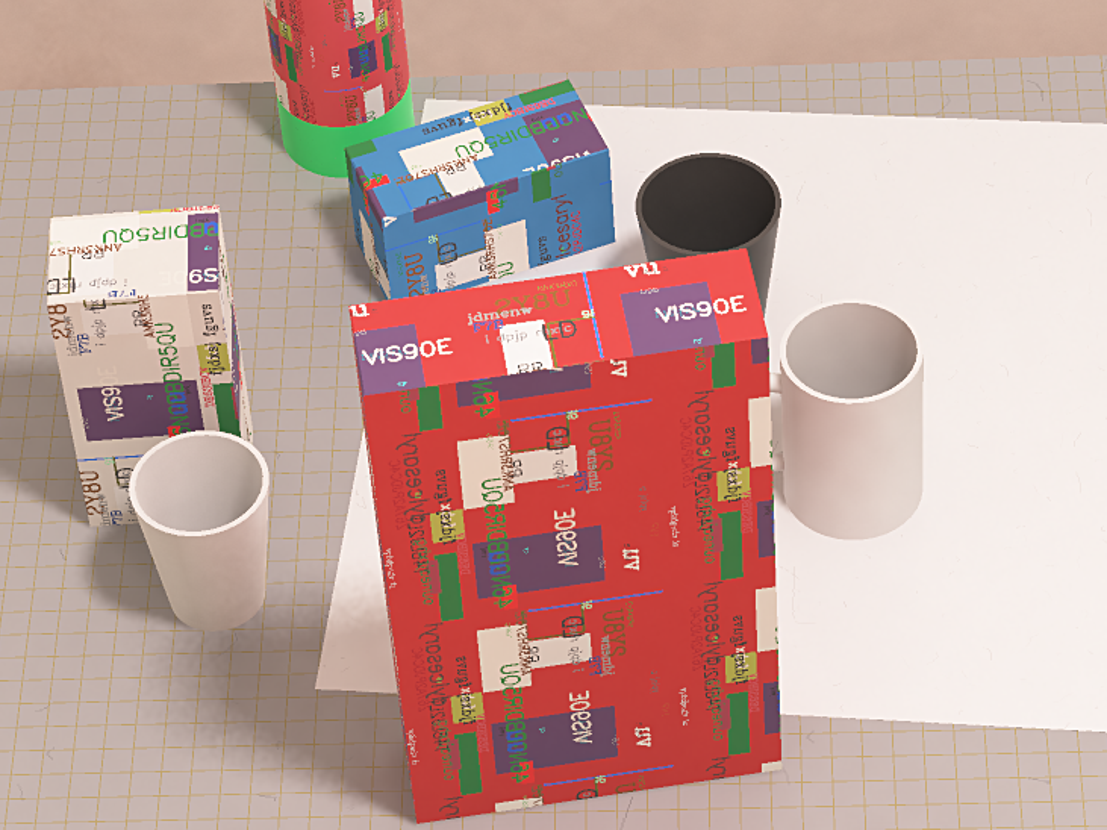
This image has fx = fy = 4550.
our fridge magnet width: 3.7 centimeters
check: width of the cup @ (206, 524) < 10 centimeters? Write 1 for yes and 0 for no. 1
